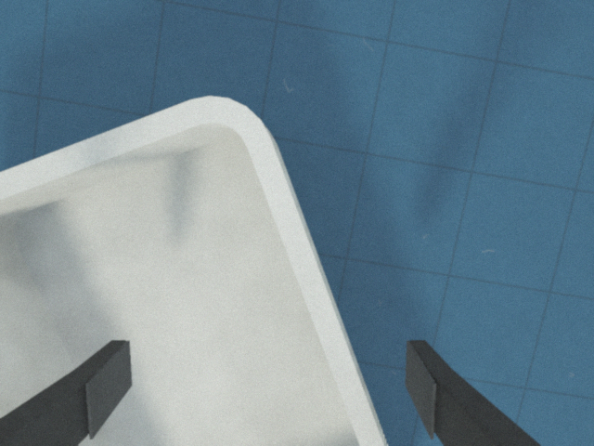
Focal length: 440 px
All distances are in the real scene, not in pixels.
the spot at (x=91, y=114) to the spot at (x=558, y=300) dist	8.5 inches.
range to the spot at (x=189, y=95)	7.2 inches.
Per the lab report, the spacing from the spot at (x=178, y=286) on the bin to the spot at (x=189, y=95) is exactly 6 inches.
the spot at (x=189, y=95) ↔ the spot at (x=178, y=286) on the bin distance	6 inches.
